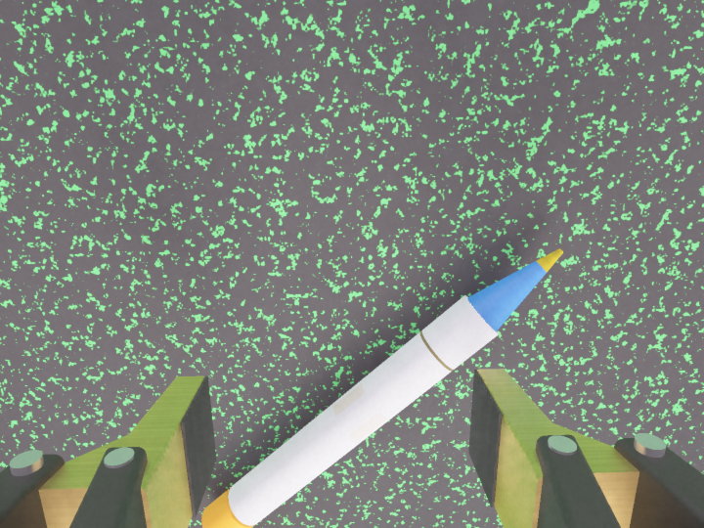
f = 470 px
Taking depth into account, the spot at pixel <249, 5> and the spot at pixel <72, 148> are 57 mm apart.
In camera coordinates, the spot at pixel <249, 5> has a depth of 110 mm.
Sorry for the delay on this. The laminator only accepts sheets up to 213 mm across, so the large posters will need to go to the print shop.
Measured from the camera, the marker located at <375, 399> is 127 mm away.
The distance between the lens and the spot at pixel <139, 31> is 112 mm.
